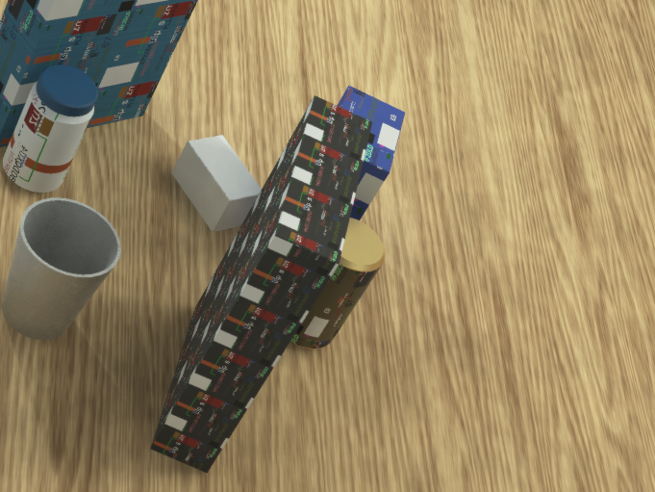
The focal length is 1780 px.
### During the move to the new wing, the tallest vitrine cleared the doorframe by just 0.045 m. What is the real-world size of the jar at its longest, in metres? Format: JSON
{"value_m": 0.13}

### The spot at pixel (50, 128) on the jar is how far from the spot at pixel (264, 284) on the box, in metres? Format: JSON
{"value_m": 0.34}

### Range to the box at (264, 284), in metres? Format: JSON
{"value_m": 1.37}

